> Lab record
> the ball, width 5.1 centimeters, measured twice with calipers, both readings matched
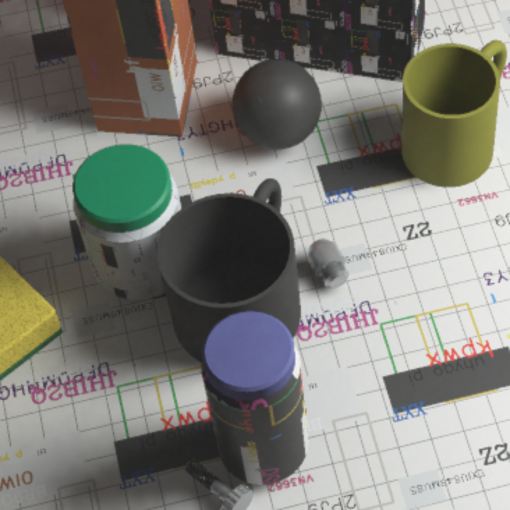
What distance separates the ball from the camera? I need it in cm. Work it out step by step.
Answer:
Physical span = 5.1 cm (given)
Edges: (245, 72), (309, 136)
Apparent span = √((309 - 245)² + (136 - 72)²) = 91 px
Focal length ≈ 1480 px
Depth = focal length · physical span / apparent span = 1480 · 5.1 / 91 = 82.9 cm
